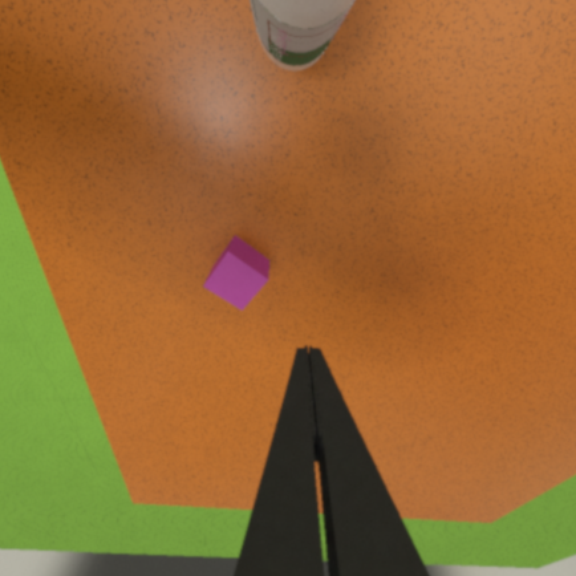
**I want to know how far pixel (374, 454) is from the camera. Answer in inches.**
15.4

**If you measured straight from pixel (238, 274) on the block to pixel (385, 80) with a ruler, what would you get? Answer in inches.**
5.9

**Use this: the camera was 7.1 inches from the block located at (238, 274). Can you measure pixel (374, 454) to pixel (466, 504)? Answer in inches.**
11.3

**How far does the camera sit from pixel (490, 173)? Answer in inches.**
7.4

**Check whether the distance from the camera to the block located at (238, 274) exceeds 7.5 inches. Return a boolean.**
False

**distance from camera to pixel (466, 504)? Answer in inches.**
18.1

